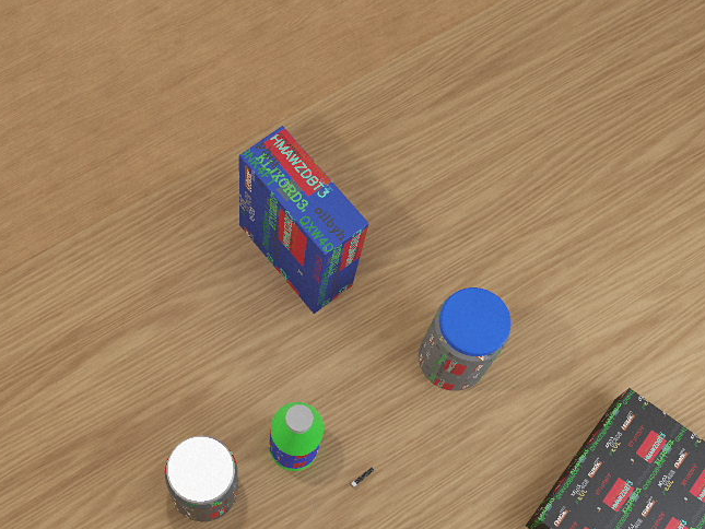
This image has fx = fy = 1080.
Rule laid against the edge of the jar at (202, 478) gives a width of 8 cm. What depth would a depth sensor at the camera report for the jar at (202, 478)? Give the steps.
Actual size = 8.0 cm (from the question)
Edge pixels: (165, 479), (237, 479)
Size in the image = 237 - 165 = 72 px
Distance = focal length * actual size / size in the image = 1080 * 8.0 / 72 = 120.0 cm
